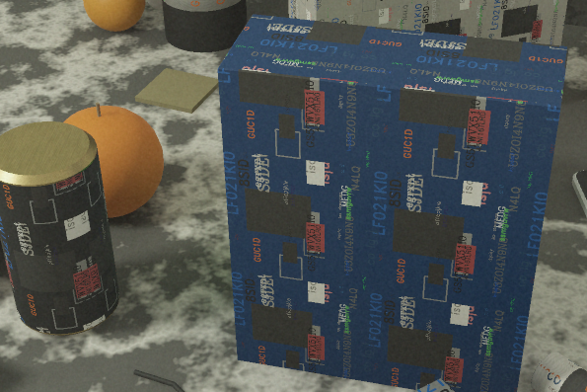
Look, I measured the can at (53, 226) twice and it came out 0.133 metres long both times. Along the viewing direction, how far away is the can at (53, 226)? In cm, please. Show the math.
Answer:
Physical size ≈ 13.3 cm (your figure)
Opposite edges: (35, 122), (67, 335)
Size in the image = √((67 − 35)² + (335 − 122)²) = 215 px
Focal length ≈ 1100 px
Depth = focal length × physical size / size in the image = 1100 × 13.3 / 215 = 68.0 cm
